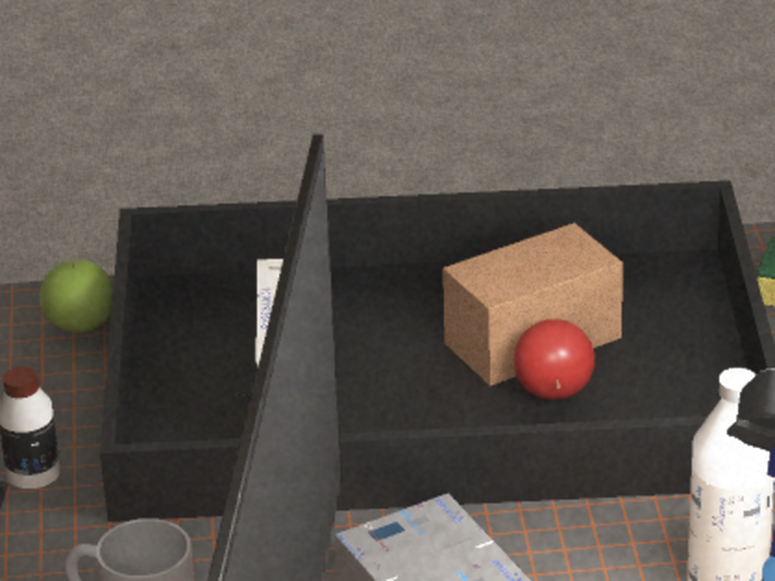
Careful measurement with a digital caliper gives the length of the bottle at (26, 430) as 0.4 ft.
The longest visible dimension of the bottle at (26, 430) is 0.4 ft.
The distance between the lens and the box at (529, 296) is 8.7 ft.
